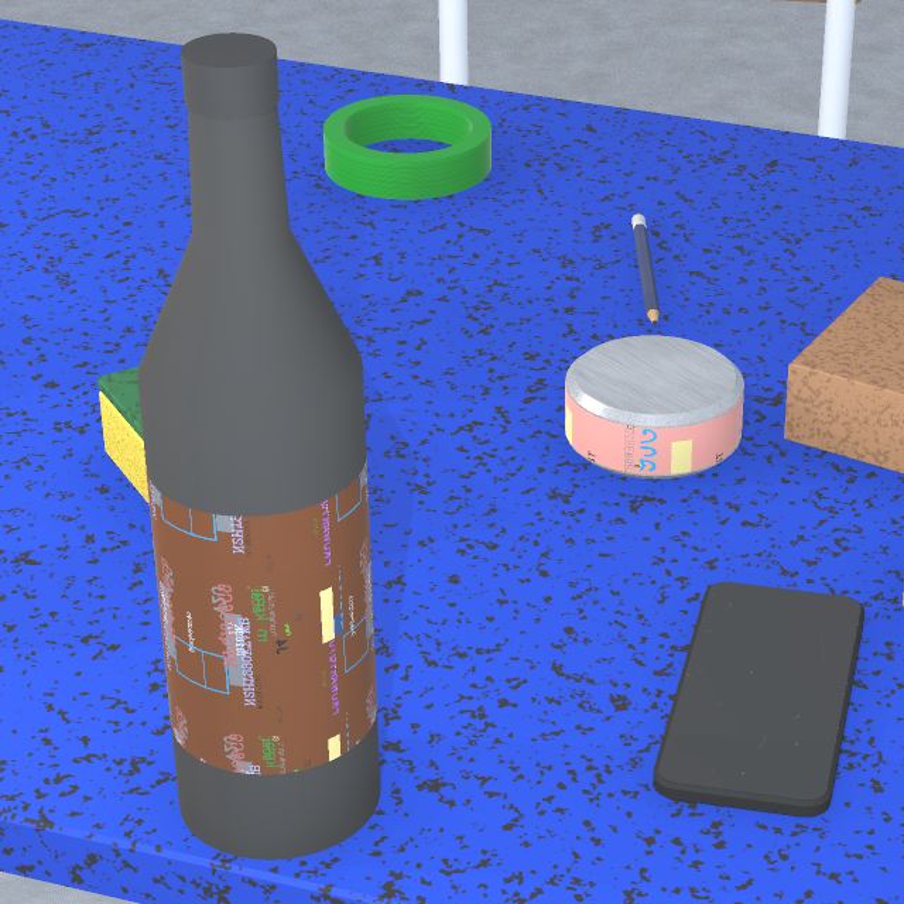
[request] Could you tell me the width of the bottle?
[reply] about 7.4 cm
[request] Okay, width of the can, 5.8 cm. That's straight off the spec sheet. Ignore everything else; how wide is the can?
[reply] 5.8 cm
